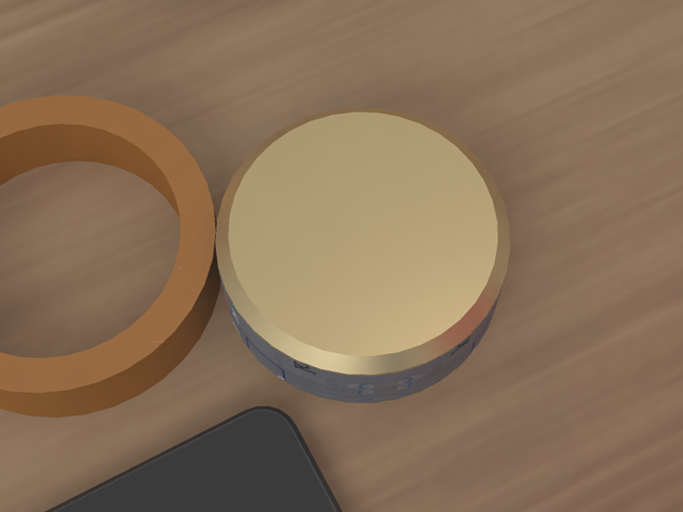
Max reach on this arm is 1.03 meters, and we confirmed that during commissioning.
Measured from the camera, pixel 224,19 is 0.42 meters away.
